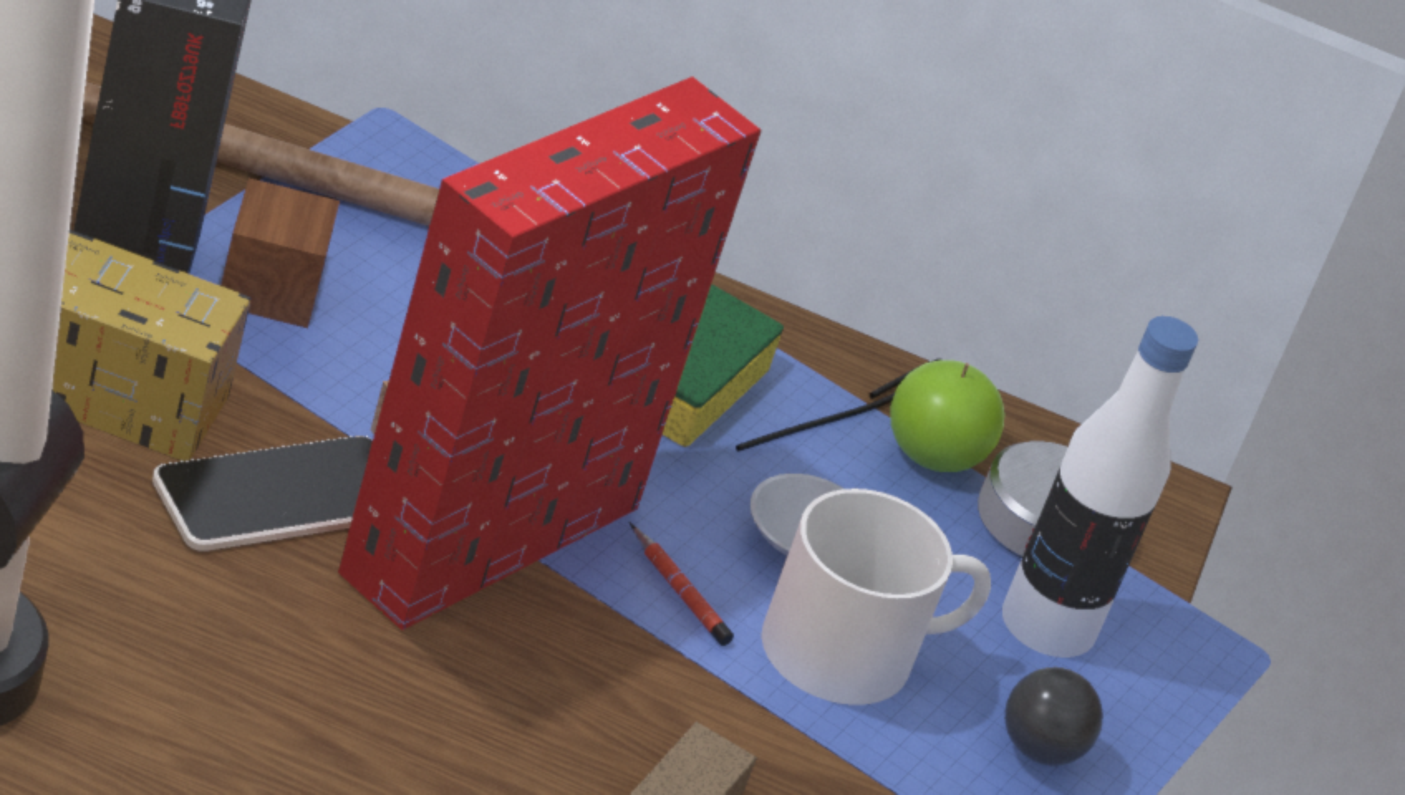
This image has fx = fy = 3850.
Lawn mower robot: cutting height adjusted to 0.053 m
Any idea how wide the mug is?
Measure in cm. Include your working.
Distance from the camera: about 223.1 cm
Edge pixels: (790, 679), (929, 517)
Size in the image = sqrt((929 - 790)^2 + (679 - 517)^2) = 213 px
Actual size = distance from the camera * size in the image / focal length = 223.1 * 213 / 3850 = 12.3 cm
